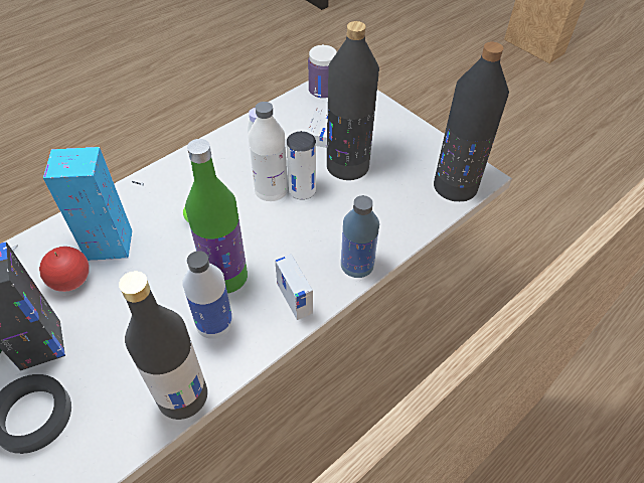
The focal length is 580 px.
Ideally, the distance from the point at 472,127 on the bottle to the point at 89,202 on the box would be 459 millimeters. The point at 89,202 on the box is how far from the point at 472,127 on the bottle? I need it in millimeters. 639 millimeters
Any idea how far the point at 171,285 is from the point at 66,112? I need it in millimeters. 1546 millimeters
